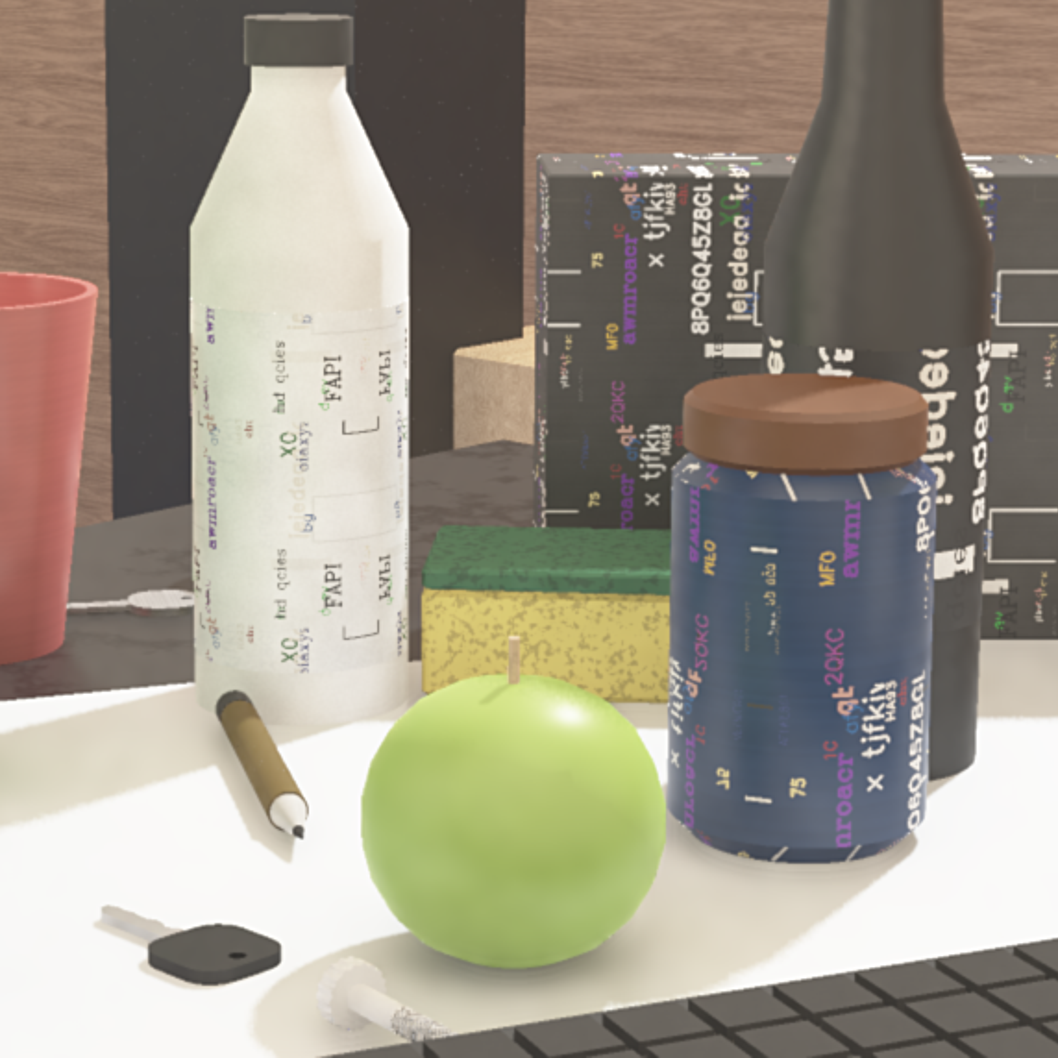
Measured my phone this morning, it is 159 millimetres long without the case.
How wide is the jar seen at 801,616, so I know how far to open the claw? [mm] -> Roughly 62 millimetres.
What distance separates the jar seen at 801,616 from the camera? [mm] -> Estimated at 715 millimetres.
